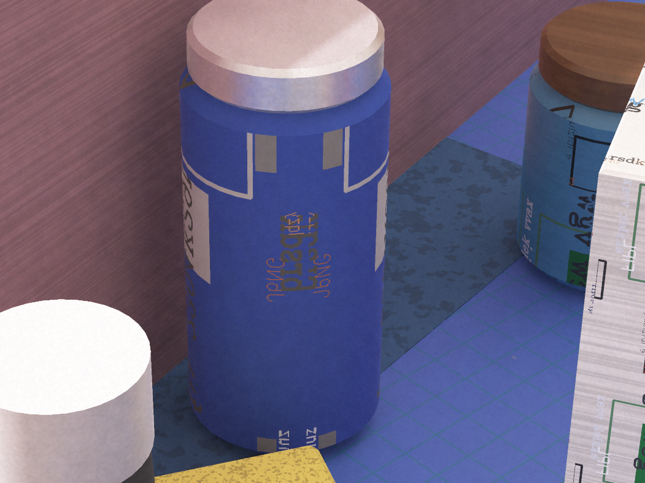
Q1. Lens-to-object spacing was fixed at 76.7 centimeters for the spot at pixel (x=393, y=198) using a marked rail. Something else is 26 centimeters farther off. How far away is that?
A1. That comes to 102.7 centimeters.

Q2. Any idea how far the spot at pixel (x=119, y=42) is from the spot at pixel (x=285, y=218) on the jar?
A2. I get 7.5 centimeters.

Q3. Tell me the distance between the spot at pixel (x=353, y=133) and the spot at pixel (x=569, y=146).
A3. Straight line: 14 centimeters.

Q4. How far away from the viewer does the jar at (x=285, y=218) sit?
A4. The camera is 57.1 centimeters from the jar at (x=285, y=218).

